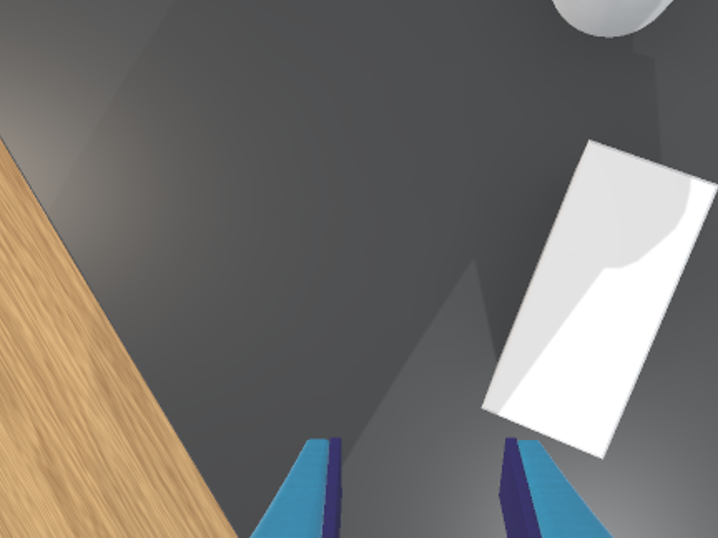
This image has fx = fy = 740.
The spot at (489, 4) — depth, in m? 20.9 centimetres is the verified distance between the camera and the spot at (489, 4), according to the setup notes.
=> 0.209 m
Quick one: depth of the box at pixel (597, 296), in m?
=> roughly 0.144 m
